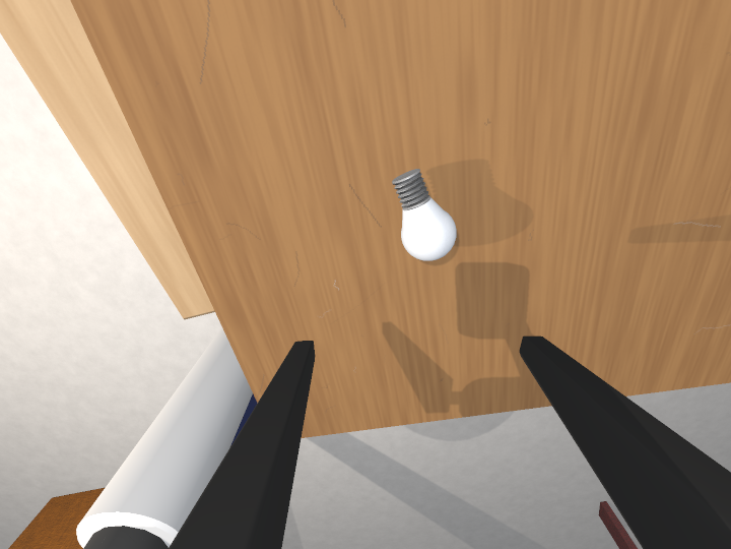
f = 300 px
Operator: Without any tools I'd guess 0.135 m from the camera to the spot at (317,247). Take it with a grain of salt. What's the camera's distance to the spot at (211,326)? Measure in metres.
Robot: 1.238
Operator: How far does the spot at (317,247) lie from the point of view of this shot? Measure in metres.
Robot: 0.161
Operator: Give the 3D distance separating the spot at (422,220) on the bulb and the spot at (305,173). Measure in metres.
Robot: 0.062
